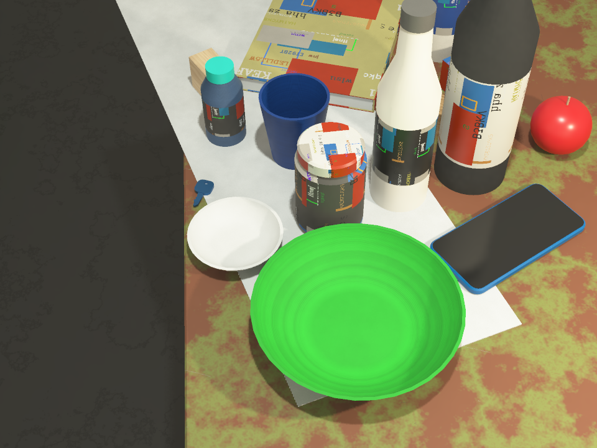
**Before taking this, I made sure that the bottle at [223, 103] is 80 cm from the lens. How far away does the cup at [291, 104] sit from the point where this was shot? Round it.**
82 cm.

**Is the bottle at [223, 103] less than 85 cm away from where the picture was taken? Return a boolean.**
True

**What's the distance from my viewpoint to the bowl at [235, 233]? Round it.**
That's 76 cm.

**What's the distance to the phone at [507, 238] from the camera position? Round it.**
That's 75 cm.

